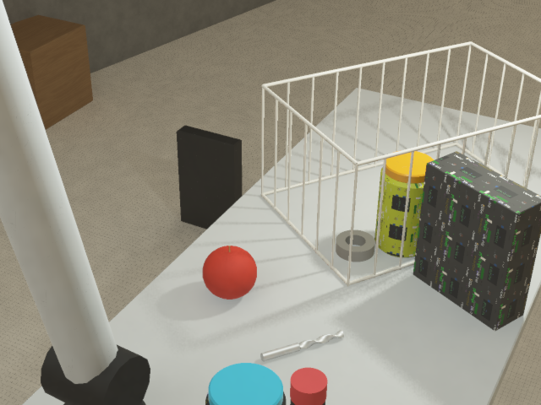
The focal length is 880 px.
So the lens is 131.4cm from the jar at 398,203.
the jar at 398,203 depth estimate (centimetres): 131.4
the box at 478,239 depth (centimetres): 119.2
